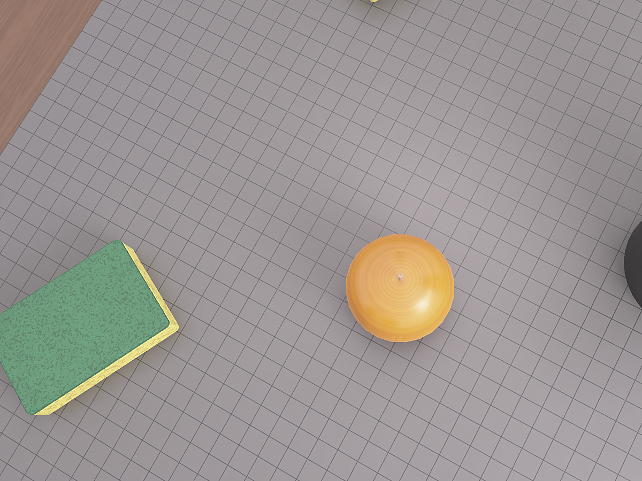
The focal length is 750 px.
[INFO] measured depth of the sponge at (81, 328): 490 millimetres
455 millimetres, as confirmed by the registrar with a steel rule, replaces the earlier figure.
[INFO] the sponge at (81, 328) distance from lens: 455 millimetres
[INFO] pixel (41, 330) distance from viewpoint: 457 millimetres
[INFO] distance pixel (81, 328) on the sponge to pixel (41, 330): 25 millimetres
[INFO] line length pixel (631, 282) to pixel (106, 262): 319 millimetres
